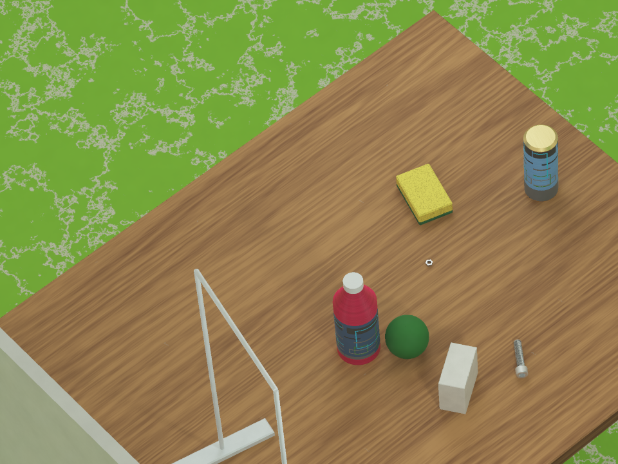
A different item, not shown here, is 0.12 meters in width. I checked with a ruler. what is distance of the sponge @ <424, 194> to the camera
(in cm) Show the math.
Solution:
Real span: about 6.2 cm
Endpoints: (407, 203), (441, 184)
Span in pixels = sqrt((441 - 407)^2 + (203 - 184)^2) = 39 px
Focal length: about 3530 px
Depth = focal length * real span / span in pixels = 3530 * 6.2 / 39 = 561.2 cm
